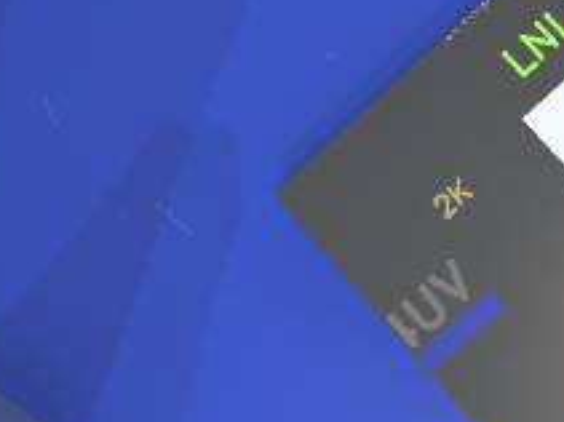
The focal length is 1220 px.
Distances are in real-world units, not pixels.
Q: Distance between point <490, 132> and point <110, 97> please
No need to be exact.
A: about 13cm
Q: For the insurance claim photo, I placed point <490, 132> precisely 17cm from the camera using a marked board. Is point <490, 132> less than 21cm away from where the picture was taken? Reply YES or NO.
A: YES
